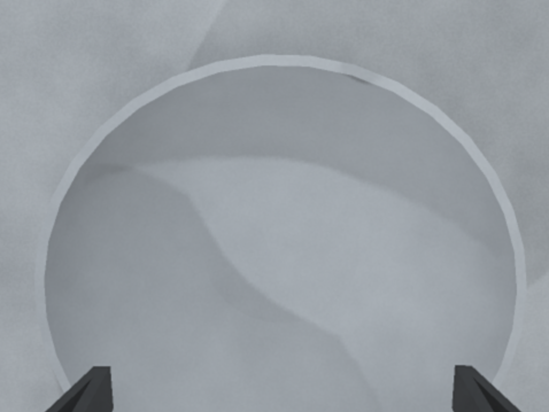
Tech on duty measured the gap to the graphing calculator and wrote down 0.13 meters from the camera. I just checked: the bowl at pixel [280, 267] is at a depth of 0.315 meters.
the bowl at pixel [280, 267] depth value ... 0.315 meters.
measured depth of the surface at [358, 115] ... 0.27 meters.
